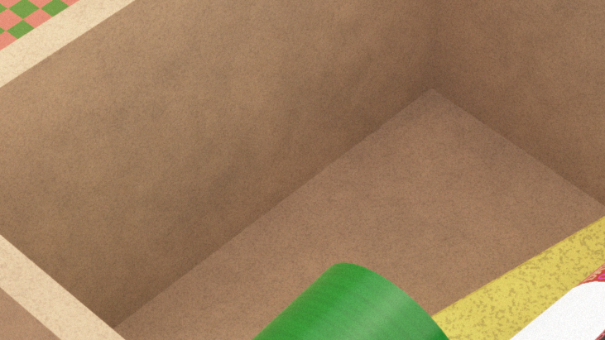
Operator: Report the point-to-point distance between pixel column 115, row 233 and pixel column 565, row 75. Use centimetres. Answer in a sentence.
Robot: Pixel column 115, row 233 and pixel column 565, row 75 are 20 centimetres apart.
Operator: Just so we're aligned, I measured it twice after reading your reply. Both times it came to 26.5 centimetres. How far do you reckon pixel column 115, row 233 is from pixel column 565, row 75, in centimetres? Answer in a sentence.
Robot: The straight-line distance between pixel column 115, row 233 and pixel column 565, row 75 is 26.5 centimetres.
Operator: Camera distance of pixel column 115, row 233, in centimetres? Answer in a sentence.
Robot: Pixel column 115, row 233 sits 98.7 centimetres from the camera.
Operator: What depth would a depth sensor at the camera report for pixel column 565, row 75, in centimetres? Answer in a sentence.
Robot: Measured from the camera, pixel column 565, row 75 is 107 centimetres away.
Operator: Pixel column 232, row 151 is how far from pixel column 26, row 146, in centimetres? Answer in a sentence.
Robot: The direct distance between pixel column 26, row 146 and pixel column 232, row 151 works out to 16.8 centimetres.
